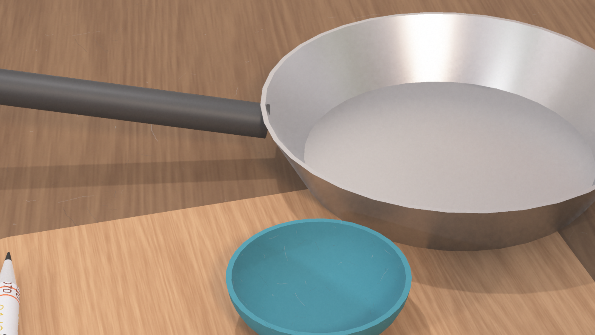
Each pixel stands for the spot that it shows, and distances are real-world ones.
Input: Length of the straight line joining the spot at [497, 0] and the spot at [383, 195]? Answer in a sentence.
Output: They're about 299mm apart.
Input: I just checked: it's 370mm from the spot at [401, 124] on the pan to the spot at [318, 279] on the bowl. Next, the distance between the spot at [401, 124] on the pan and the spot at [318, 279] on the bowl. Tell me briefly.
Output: From what you told me, 370mm.
